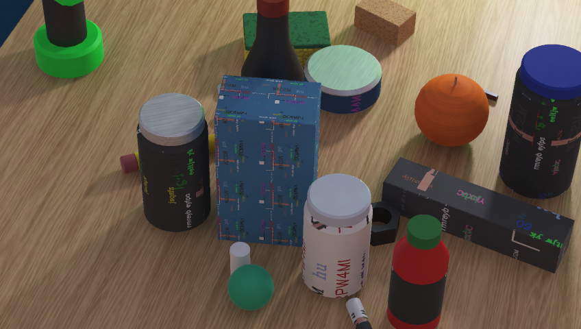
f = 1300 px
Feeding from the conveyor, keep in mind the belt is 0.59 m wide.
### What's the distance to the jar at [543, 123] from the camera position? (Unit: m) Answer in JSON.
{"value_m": 1.25}

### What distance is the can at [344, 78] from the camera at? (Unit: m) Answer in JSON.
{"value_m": 1.405}

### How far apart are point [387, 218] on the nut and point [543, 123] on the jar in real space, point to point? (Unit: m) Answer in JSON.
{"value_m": 0.178}

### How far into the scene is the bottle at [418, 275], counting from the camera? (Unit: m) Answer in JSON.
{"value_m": 1.142}

